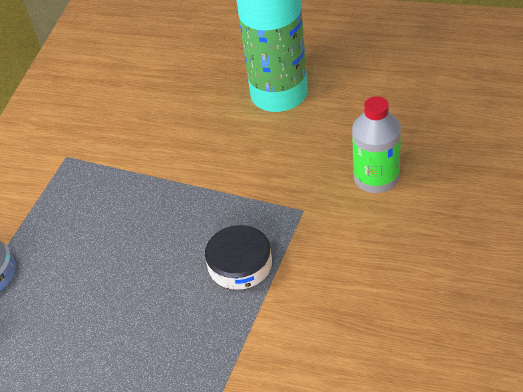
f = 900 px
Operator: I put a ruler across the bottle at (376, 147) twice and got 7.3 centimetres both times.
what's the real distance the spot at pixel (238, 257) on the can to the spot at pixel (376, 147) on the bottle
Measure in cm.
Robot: 27.5 cm
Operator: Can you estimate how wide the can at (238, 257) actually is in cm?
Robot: 10.1 cm
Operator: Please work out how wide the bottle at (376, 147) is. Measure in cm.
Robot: 7.3 cm
